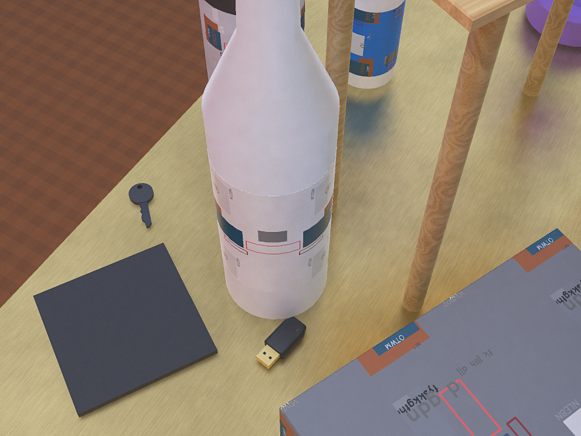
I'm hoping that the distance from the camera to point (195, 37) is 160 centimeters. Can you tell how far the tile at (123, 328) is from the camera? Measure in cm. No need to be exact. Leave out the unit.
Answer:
54
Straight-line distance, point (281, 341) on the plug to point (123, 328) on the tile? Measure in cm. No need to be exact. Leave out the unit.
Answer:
11
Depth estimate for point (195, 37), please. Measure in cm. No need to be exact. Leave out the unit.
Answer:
190
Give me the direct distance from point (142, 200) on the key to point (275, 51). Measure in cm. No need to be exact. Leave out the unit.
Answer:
27
